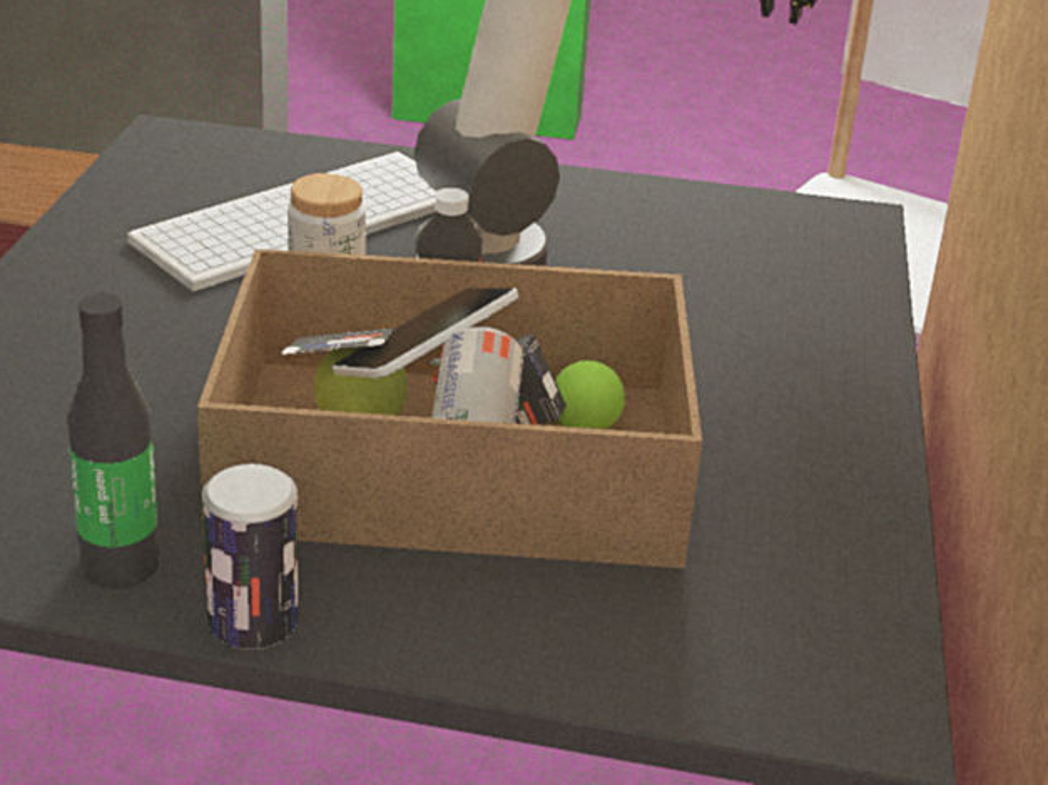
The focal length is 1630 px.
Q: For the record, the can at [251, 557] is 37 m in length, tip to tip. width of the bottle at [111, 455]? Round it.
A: 0.06 m.
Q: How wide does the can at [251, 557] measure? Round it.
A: 0.06 m.
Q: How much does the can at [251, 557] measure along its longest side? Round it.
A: I think there's been a mix-up: it looks like 0.13 m, not 37 m.
